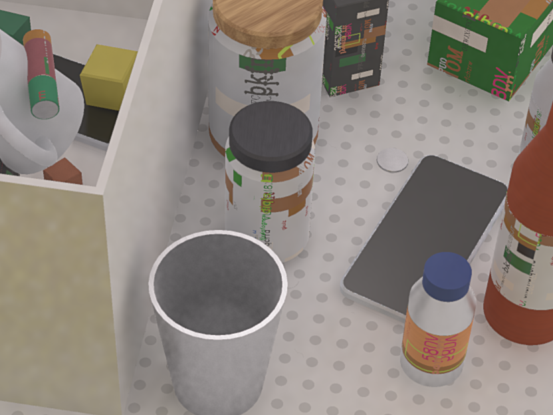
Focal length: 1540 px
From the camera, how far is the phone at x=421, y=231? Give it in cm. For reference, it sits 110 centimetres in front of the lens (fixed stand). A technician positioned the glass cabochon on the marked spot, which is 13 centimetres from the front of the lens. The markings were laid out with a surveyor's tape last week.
According to the information above, 110 centimetres.
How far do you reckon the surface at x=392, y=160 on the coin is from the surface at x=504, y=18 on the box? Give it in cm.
It comes to 13.7 centimetres.
